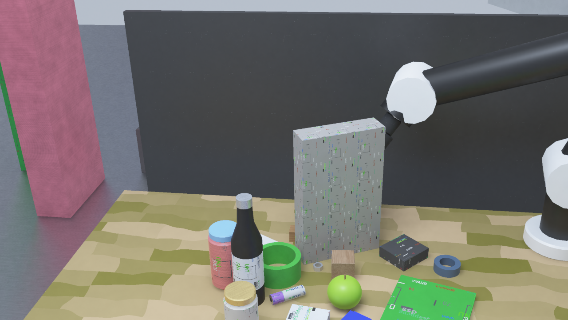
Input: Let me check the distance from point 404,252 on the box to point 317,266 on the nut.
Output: About 18.6 cm.
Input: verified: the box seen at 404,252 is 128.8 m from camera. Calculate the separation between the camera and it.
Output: Roughly 128.8 cm. The 128.8 m figure must have the wrong number or unit.
